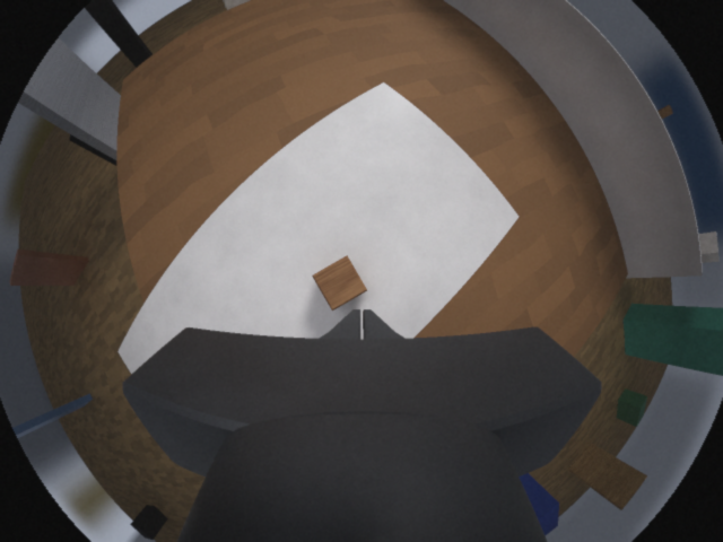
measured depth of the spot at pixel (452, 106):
24.8 cm
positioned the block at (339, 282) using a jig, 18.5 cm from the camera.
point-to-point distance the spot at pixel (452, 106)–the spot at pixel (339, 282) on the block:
25.8 cm
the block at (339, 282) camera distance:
18.5 cm
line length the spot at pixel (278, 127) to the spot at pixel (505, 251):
28.7 cm
